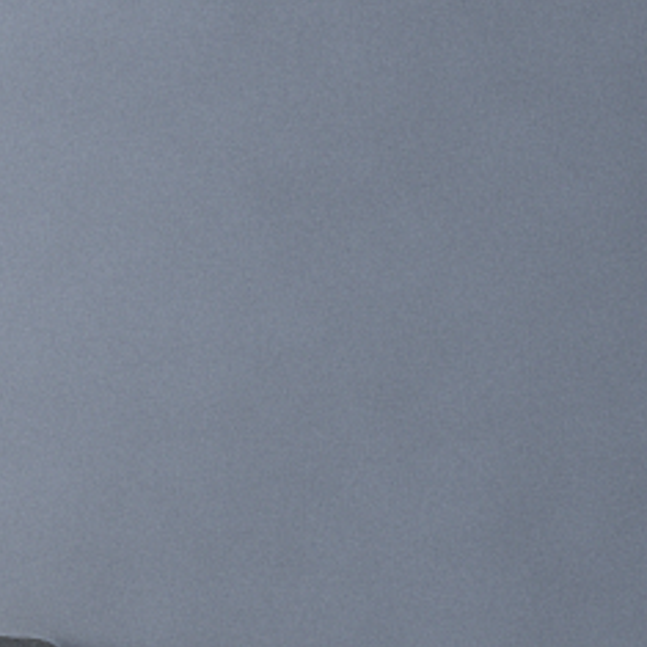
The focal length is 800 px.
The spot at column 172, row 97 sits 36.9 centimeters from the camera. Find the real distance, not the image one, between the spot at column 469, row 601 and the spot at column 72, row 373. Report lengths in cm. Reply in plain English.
Straight-line distance, the spot at column 469, row 601 to the spot at column 72, row 373: 17.4 centimeters.
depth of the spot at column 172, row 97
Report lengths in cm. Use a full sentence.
The distance from the camera to the spot at column 172, row 97 is 36.9 centimeters.
